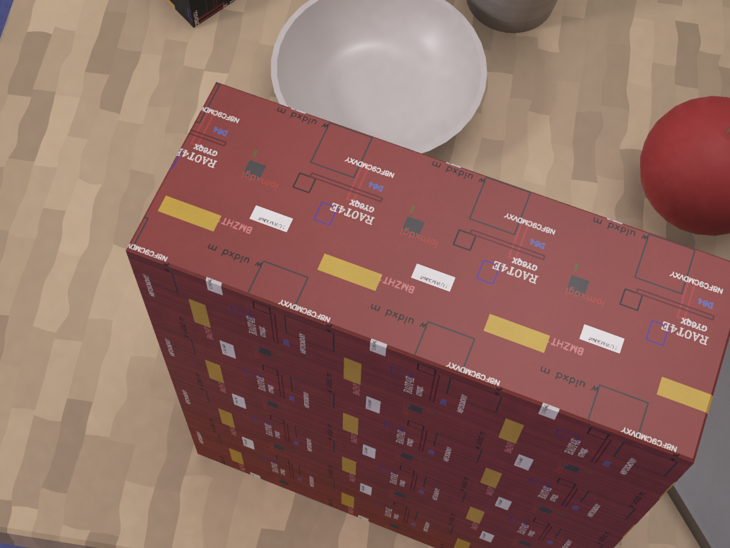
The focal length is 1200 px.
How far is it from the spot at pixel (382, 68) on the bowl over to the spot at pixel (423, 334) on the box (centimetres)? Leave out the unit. 31.1
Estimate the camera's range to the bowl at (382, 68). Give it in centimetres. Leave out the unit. 63
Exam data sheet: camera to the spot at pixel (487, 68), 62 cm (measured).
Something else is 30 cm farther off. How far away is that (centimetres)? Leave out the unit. 92
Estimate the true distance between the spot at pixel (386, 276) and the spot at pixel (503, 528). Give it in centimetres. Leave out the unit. 14.7
